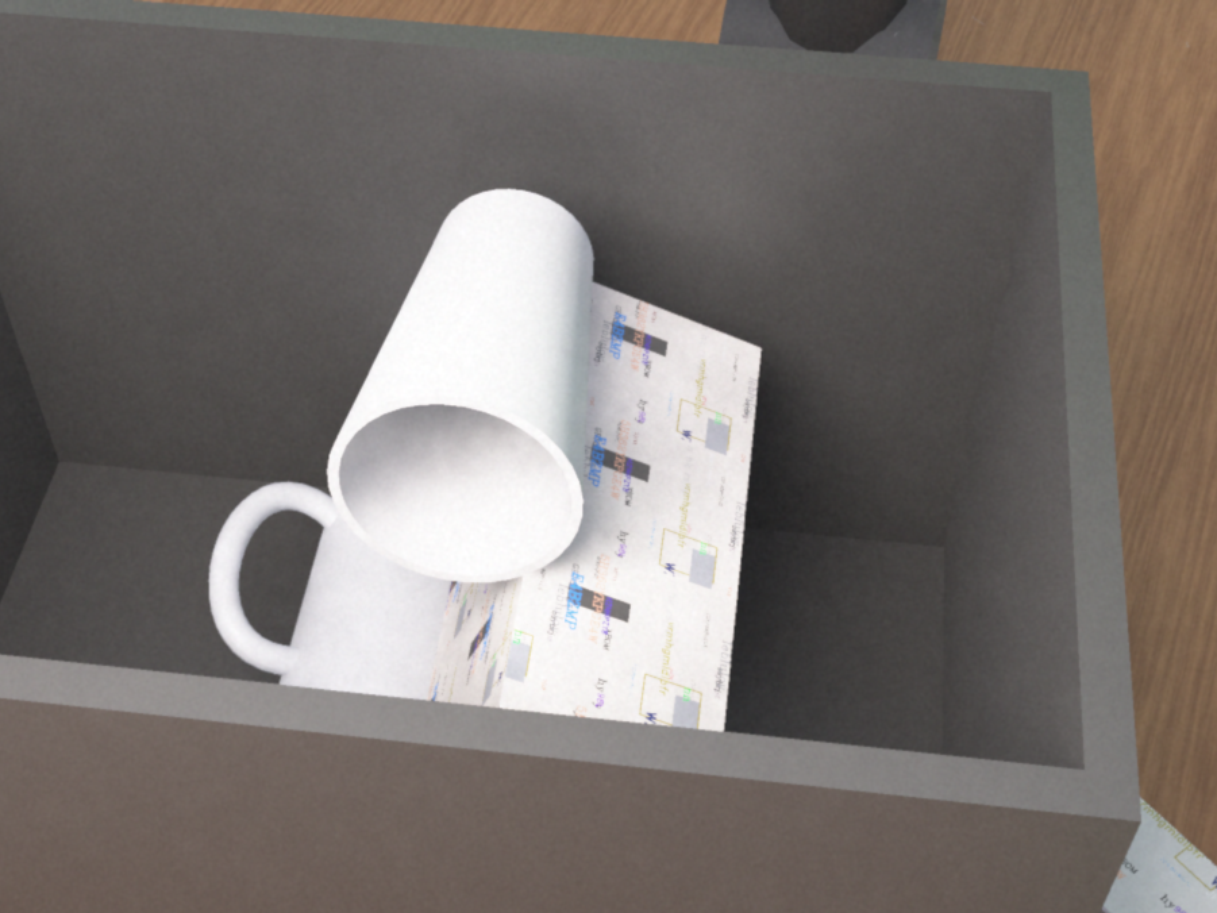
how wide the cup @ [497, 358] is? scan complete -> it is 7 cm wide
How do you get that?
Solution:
Physical span ≈ 7.0 cm (from the question)
So the width is 7.0 cm.
